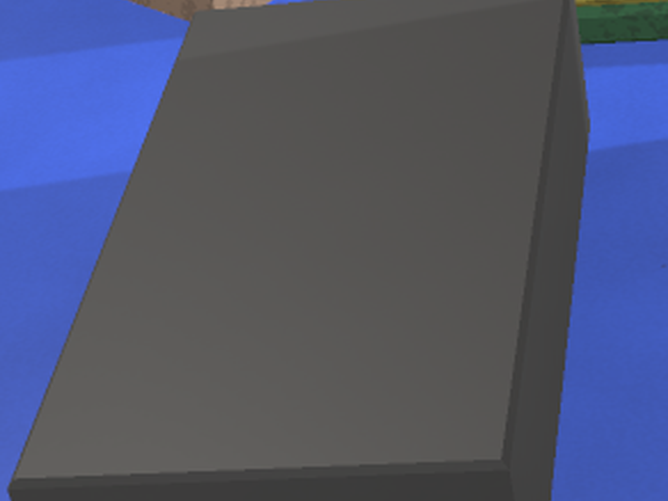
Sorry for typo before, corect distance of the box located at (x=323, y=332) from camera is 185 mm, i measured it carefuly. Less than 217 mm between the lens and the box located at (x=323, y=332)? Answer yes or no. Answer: Yes.
